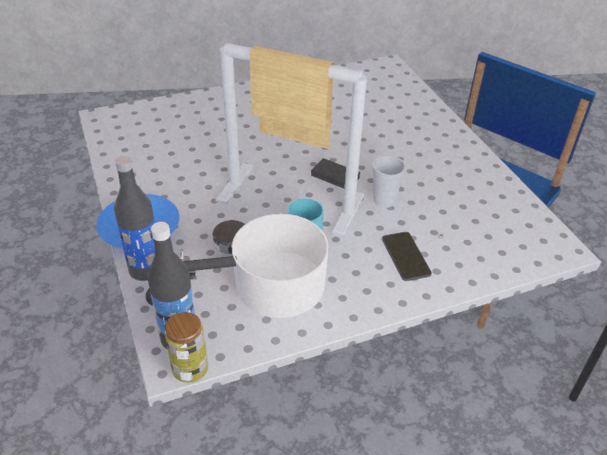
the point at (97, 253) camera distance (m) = 2.76
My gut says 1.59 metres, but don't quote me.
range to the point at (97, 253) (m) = 2.76
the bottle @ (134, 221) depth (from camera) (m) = 1.32
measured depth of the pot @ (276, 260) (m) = 1.49
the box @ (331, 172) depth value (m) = 1.7
